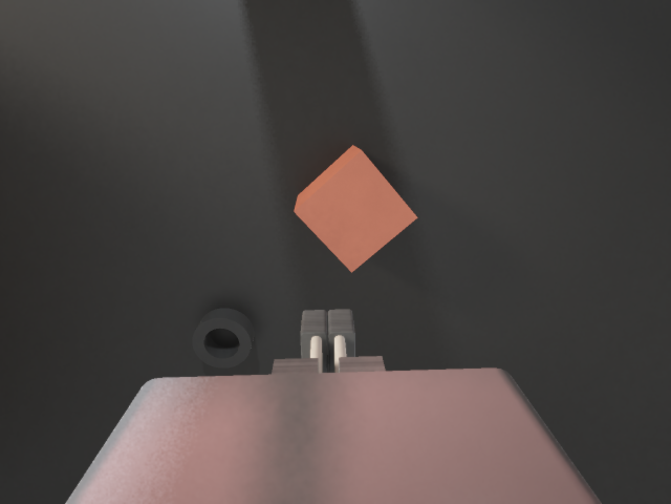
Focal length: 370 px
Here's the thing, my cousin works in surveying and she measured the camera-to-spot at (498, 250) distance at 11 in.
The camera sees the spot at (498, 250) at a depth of 11 in.
